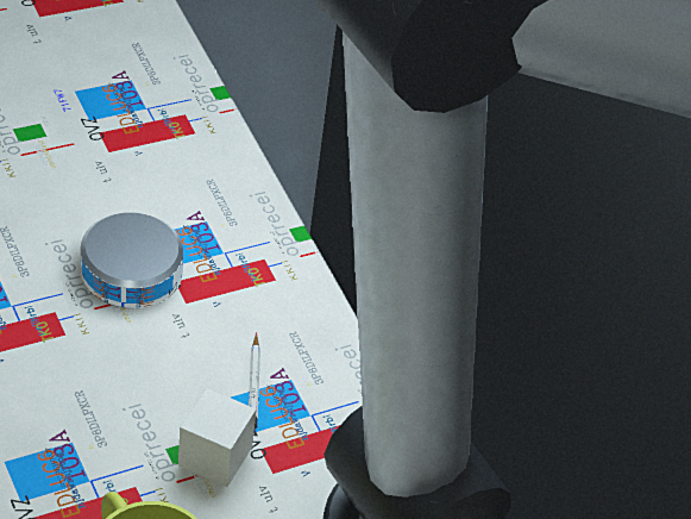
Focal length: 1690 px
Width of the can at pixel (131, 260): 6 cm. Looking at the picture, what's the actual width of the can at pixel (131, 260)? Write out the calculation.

Physical span ≈ 6.0 cm (your figure)
No estimate is needed, so the answer is 6.0 cm.
